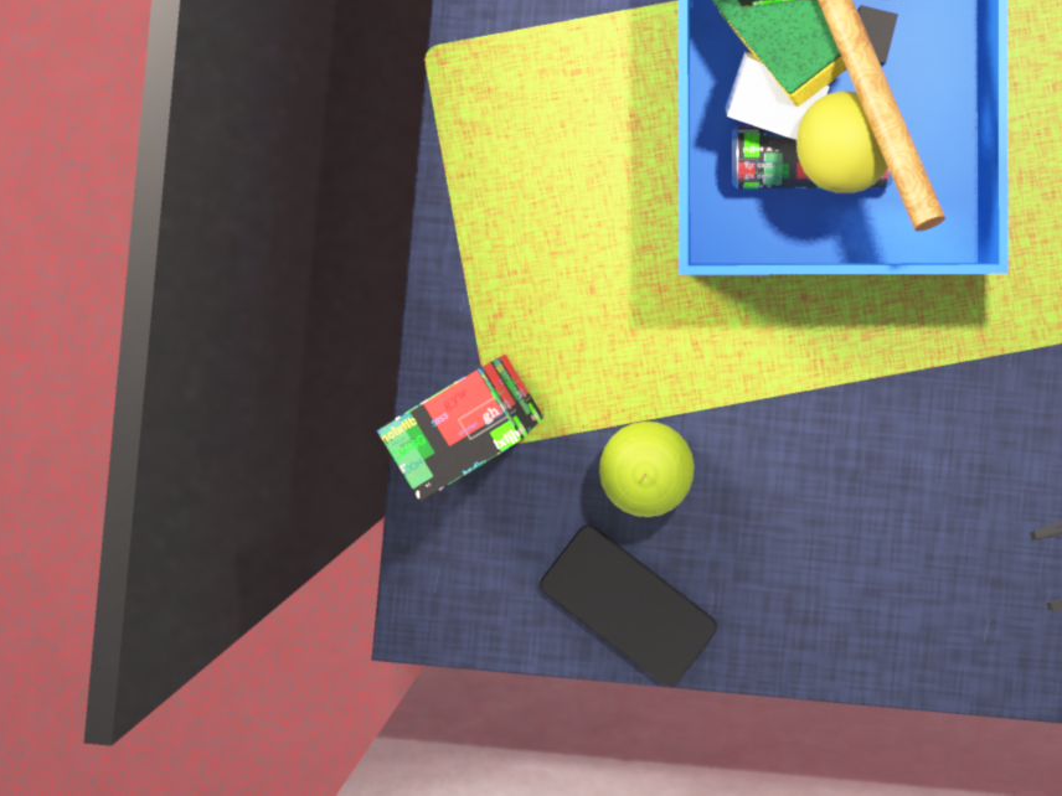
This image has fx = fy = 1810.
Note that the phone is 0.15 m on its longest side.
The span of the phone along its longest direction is 0.15 m.
